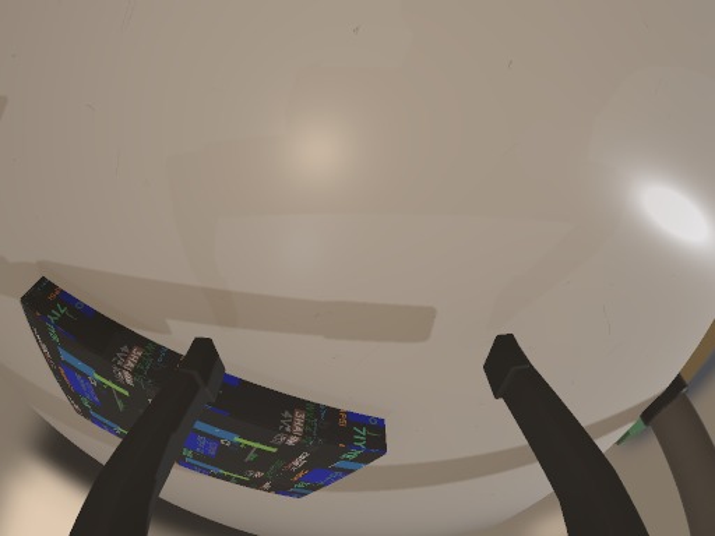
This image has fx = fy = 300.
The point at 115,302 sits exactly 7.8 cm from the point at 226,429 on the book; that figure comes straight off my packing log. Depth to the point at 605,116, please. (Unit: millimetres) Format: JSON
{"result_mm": 61}
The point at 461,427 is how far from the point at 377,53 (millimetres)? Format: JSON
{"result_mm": 190}
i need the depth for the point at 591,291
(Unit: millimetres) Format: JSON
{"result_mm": 99}
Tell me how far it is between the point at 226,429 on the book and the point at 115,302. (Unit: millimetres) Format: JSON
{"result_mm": 78}
